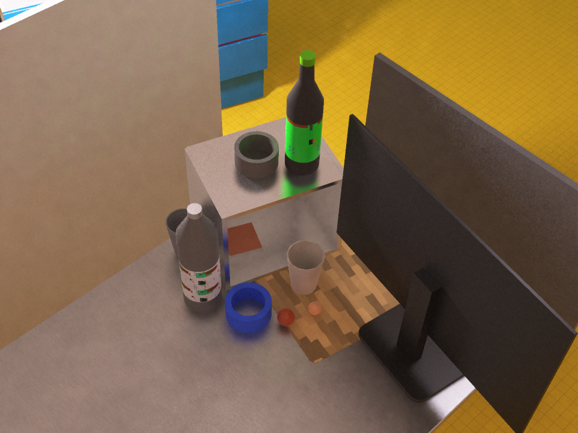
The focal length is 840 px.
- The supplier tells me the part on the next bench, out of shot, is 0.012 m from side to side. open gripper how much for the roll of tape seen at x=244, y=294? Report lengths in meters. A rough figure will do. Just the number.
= 0.1
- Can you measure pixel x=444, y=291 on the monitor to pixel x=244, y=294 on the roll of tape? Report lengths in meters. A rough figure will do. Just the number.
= 0.5
